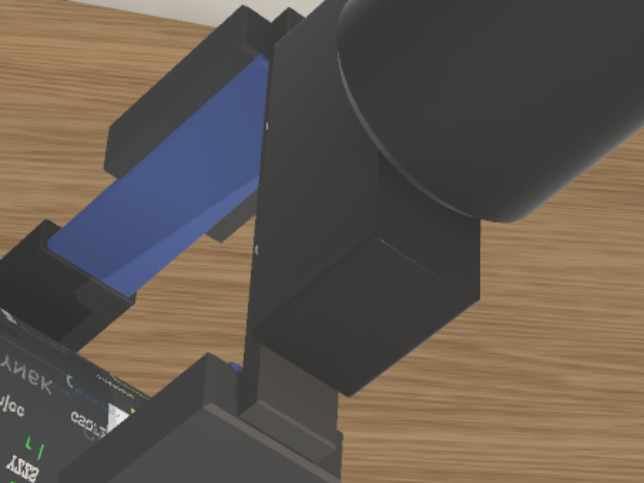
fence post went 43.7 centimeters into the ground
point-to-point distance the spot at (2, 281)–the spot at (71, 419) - 4.8 centimeters
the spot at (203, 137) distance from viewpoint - 56.5 centimeters
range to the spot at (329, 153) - 50 centimeters
